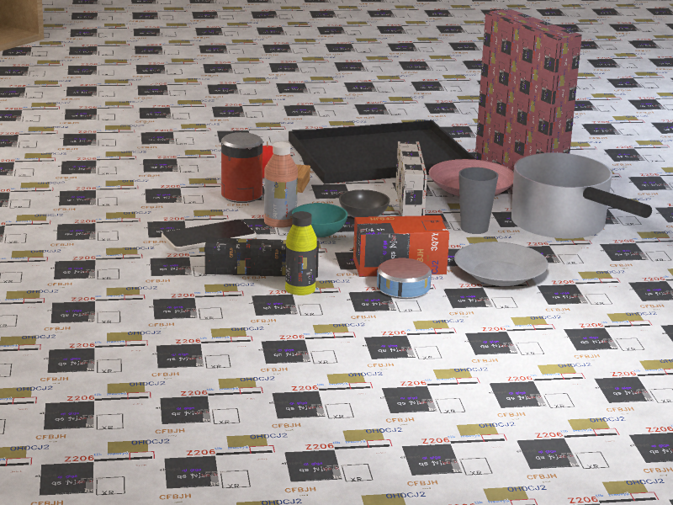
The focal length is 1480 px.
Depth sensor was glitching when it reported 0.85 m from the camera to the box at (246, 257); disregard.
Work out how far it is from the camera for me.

2.35 m.

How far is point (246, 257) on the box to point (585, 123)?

1.04 m.

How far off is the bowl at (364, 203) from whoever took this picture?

2.63 m.

